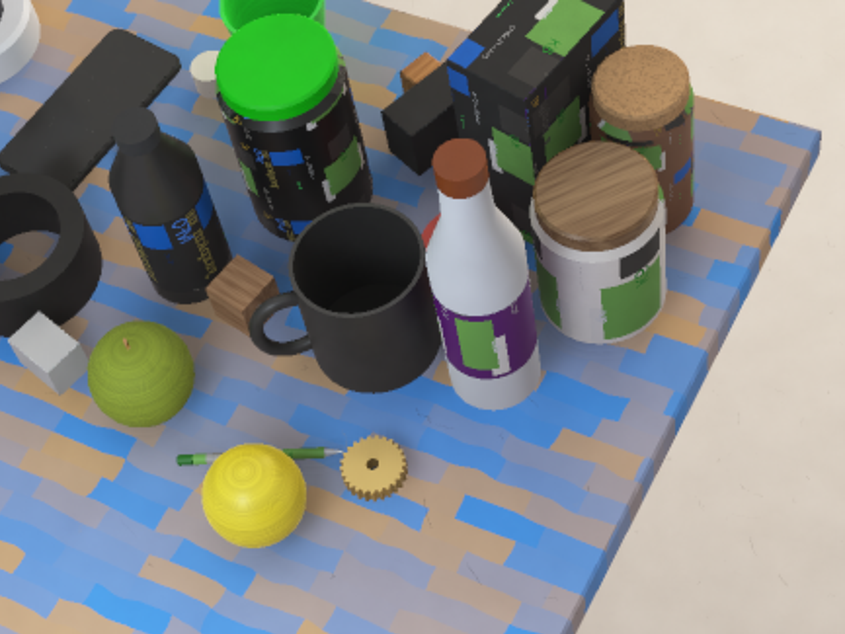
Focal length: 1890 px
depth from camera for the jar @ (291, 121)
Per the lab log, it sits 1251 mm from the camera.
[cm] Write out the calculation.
Depth ~ 125.1 cm (from the question)
There's nothing to calculate: the depth is 125.1 cm.
